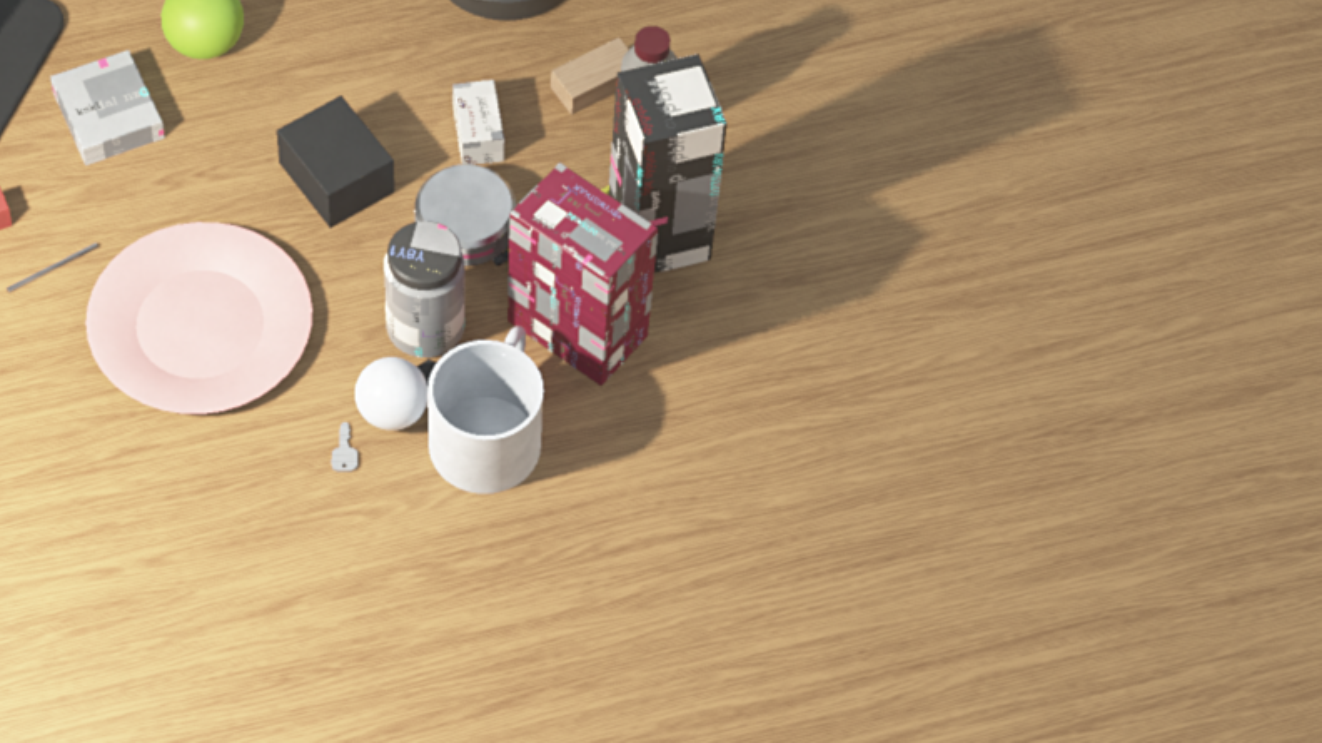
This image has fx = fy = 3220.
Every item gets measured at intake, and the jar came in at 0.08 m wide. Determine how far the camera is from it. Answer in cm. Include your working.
Physical span ≈ 8.0 cm (given)
Opposite edges: (386, 288), (463, 288)
Span in the image = 463 - 386 = 77 px
Distance from the camera = focal length * physical span / span in the image = 3220 * 8.0 / 77 = 334.5 cm
